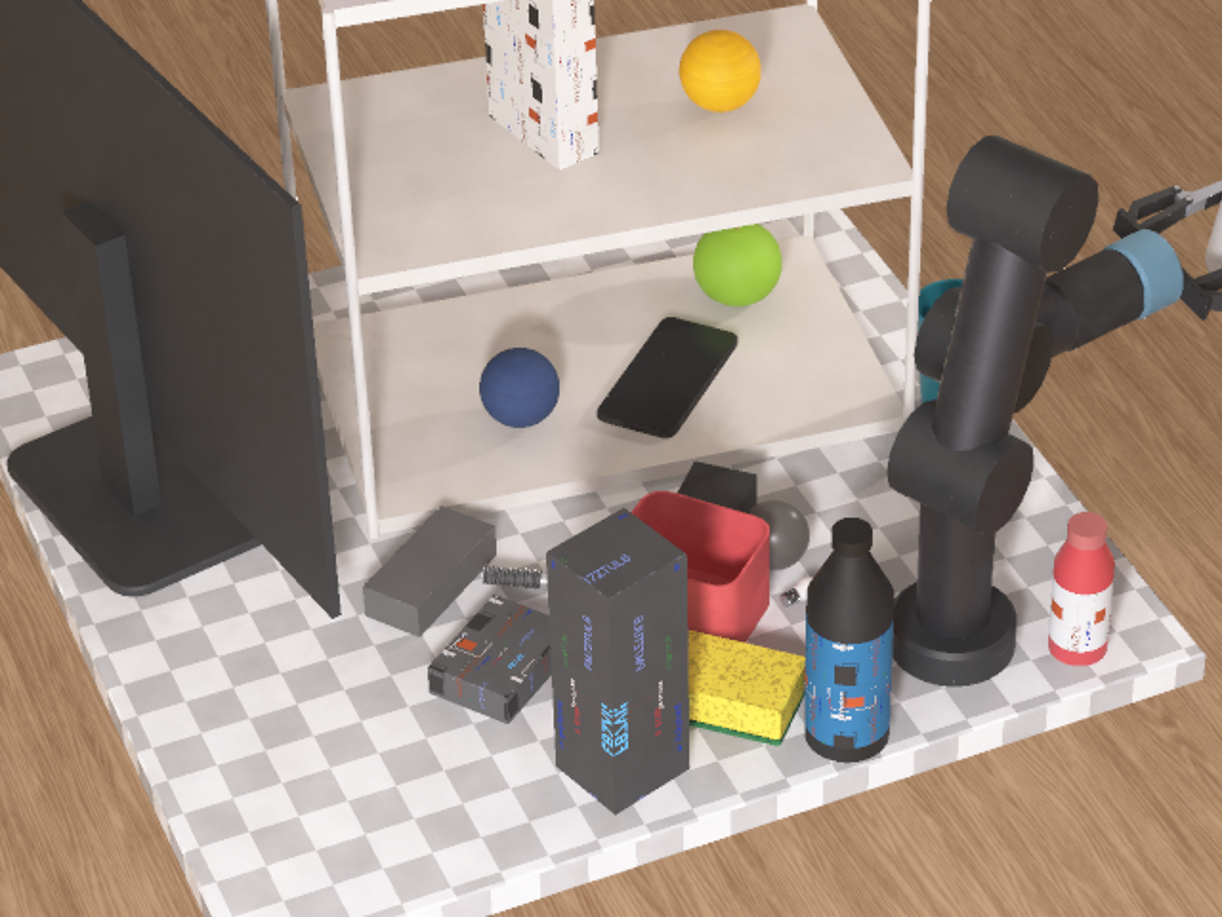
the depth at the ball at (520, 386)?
2.92 m
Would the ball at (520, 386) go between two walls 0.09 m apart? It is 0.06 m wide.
yes
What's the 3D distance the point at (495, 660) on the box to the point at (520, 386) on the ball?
0.27 m
